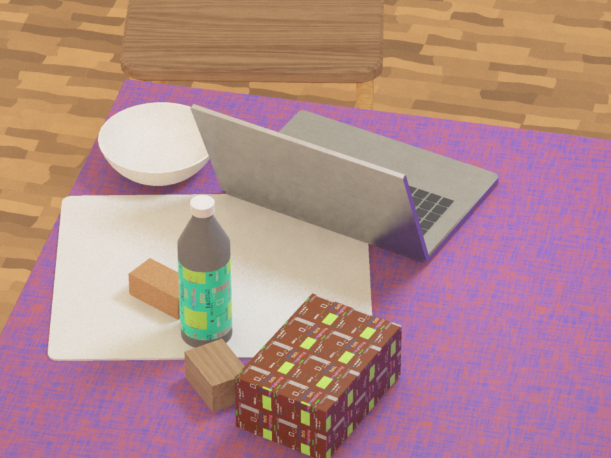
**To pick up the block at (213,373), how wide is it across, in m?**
Edge to edge, the block at (213,373) spans 0.07 metres.

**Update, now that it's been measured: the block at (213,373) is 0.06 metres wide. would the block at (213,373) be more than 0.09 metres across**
nope

